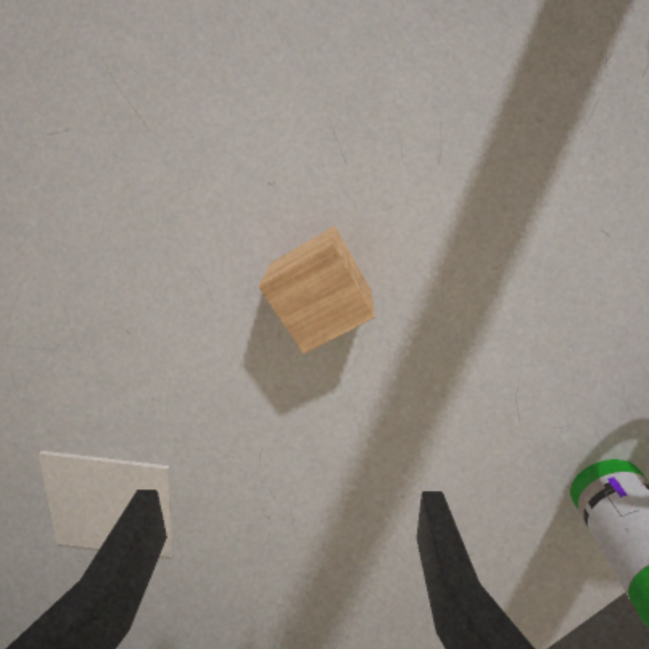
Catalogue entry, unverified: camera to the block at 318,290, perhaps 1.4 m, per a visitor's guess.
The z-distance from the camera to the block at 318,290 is 0.27 m.
